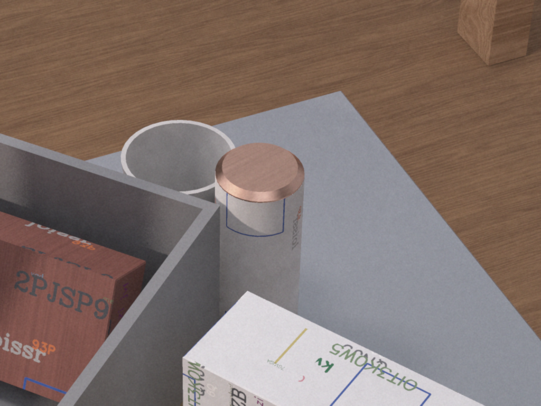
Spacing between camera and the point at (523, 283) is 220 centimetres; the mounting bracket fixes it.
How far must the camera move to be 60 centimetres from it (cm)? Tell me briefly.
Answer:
That comes to 160 centimetres.
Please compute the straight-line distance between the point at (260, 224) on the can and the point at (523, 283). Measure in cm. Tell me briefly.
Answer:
It comes to 118.5 centimetres.
